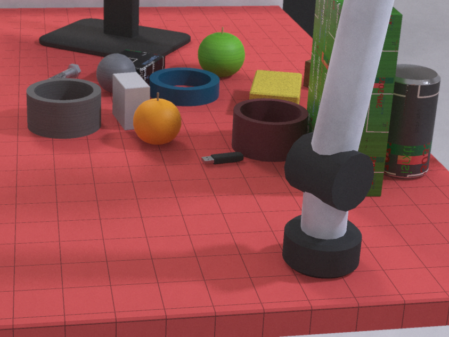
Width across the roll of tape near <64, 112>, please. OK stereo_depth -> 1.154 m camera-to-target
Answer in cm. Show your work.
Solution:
Distance ~ 115.4 cm (your figure)
Edges: (26, 108), (100, 108)
Size in pixels = 100 - 26 = 74 px
Focal length ~ 910 px
Real size = distance * size in pixels / focal length = 115.4 * 74 / 910 = 9.4 cm
